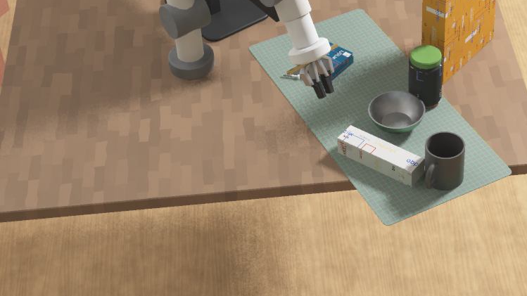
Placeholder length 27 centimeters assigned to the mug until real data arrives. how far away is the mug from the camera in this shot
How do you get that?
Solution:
Actual size ≈ 11.3 cm
Opposite edges: (443, 190), (445, 131)
Size in pixels = √((445 − 443)² + (190 − 131)²) = 59 px
Focal length ≈ 1200 px
Distance = focal length × actual size ÷ size in pixels = 1200 × 11.3 ÷ 59 = 229.8 cm
